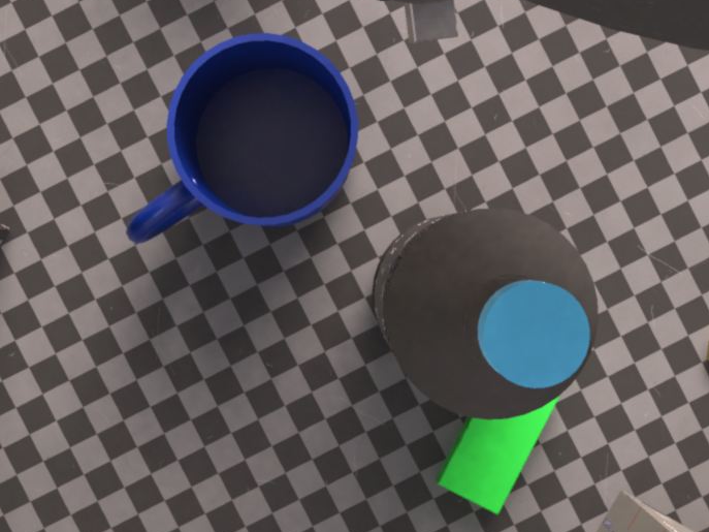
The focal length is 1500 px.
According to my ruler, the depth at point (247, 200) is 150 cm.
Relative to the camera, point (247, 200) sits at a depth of 150 cm.
